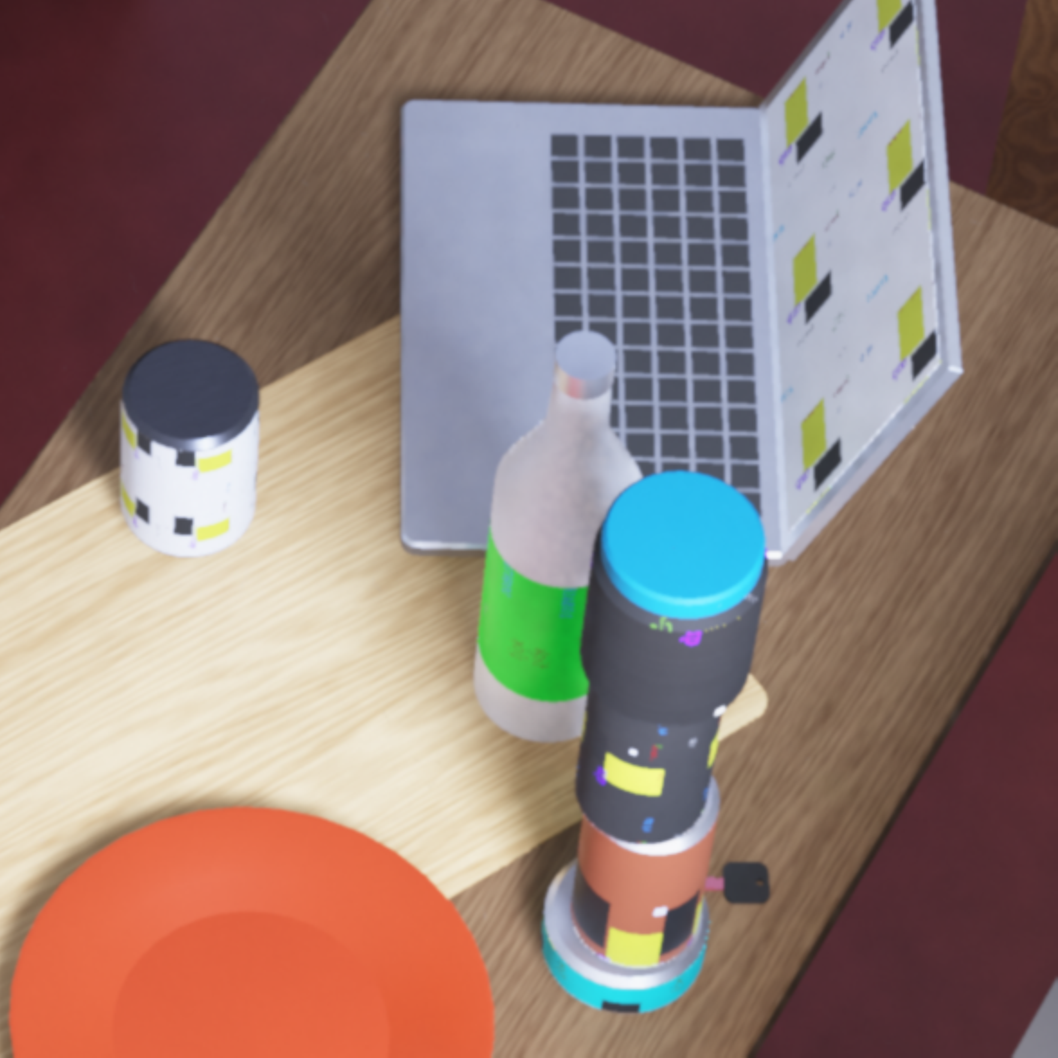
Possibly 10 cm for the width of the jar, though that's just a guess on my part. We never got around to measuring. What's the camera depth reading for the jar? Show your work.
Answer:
Actual span ~ 8.1 cm
Edges: (588, 584), (760, 613)
Apparent span = sqrt((760 - 588)**2 + (613 - 584)**2) = 174 px
Focal length ~ 5560 px
Distance = focal length * actual span / apparent span = 5560 * 8.1 / 174 = 258.8 cm
